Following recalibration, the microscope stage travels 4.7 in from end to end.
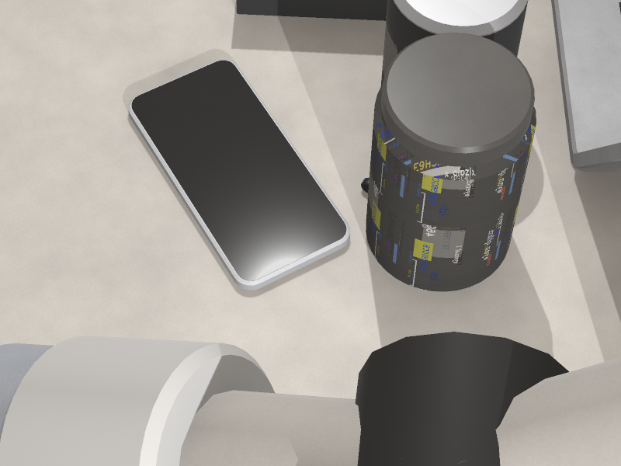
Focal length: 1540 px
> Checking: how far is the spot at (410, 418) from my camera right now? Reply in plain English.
The scene depth at the spot at (410, 418) is 14.3 in.
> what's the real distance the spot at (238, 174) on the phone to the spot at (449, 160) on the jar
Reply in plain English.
Between the spot at (238, 174) on the phone and the spot at (449, 160) on the jar, the distance is 6.7 in.
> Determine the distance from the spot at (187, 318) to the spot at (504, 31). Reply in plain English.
The 3D distance between the spot at (187, 318) and the spot at (504, 31) comes to 8.9 in.
